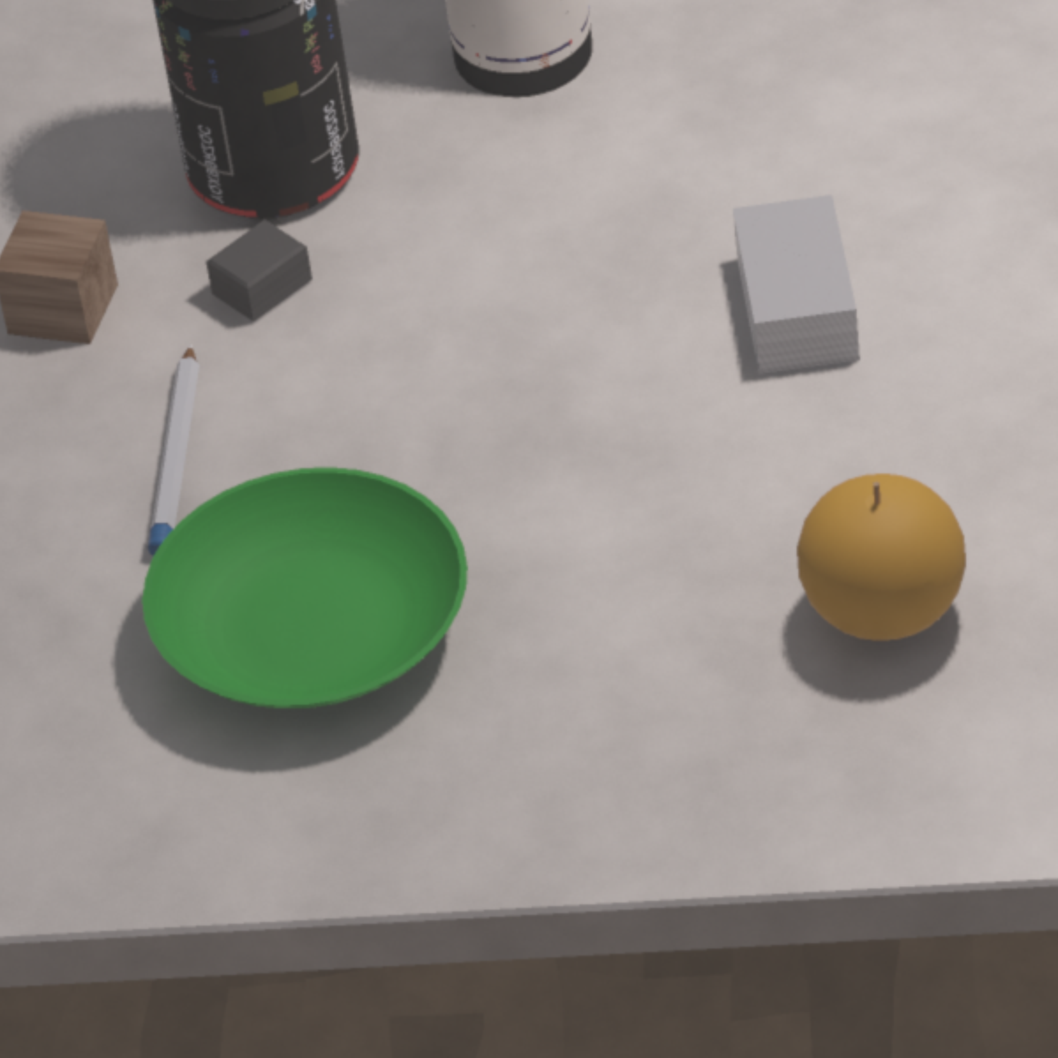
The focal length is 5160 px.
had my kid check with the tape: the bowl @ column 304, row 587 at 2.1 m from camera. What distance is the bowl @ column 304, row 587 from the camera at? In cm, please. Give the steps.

Distance ≈ 210.0 cm (from the question)
No estimate is needed, so the answer is 210.0 cm.
